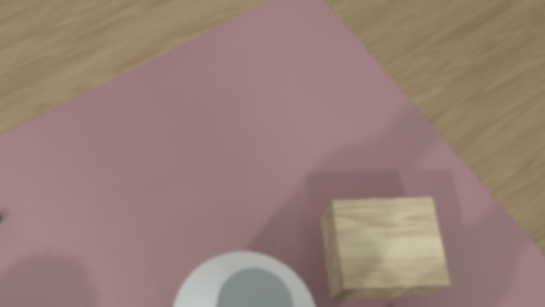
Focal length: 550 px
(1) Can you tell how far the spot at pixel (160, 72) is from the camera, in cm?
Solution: 43.7 cm from the camera.
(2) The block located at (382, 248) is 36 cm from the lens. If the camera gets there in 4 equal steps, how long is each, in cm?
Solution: That would be 9 cm.
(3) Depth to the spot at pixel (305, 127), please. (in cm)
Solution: That's 43.3 cm.
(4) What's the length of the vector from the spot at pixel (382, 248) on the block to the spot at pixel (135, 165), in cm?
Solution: I get 18.3 cm.
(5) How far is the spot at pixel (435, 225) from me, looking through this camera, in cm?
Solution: It's 37.1 cm away.
